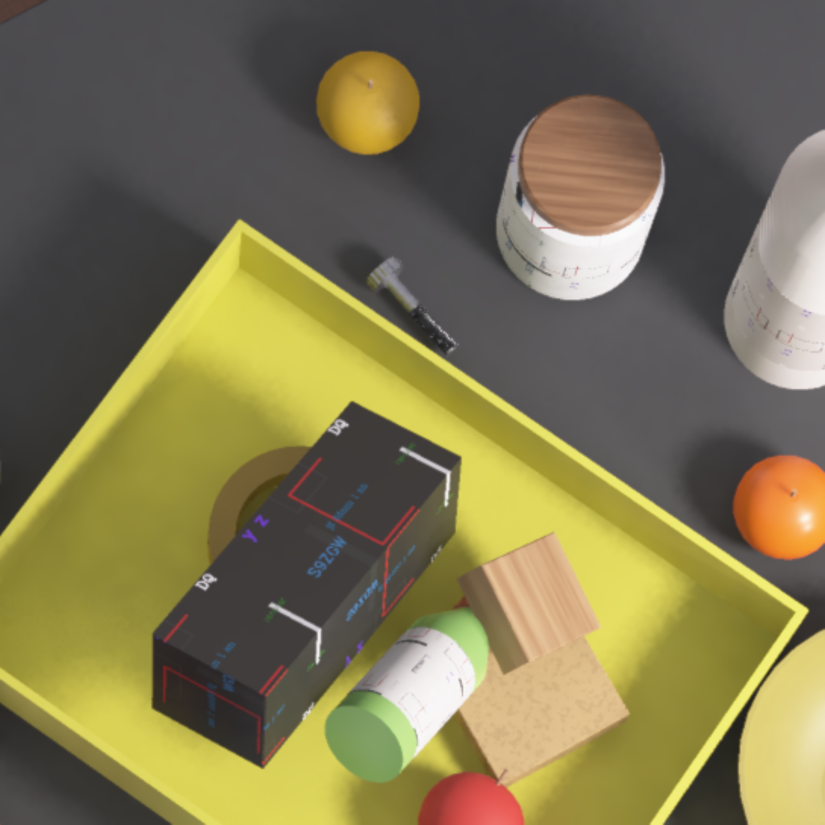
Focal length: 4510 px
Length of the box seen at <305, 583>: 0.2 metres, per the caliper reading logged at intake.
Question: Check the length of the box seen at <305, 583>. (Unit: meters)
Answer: 0.2 metres

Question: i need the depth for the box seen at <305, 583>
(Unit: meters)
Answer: approx. 2.32 metres

